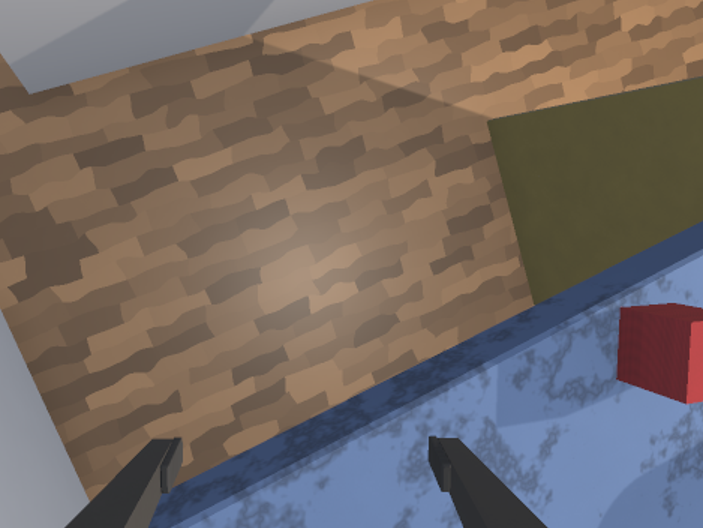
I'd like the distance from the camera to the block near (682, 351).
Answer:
around 9.7 inches
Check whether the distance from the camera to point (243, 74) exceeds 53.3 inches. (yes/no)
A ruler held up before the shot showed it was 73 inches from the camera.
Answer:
yes
